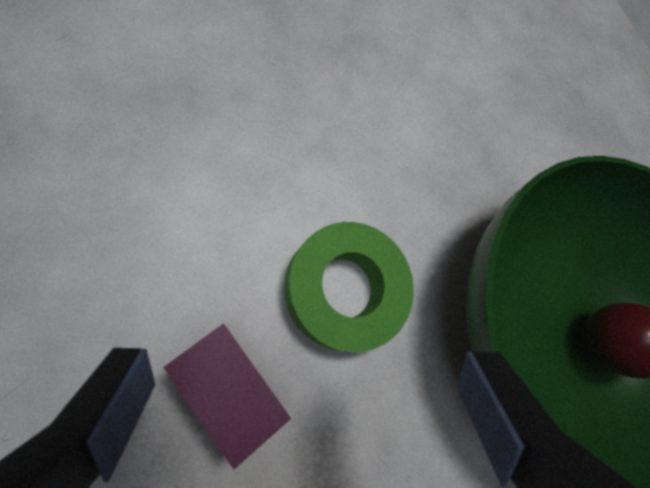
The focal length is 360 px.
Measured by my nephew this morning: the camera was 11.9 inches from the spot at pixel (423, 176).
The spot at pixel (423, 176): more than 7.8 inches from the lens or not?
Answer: yep
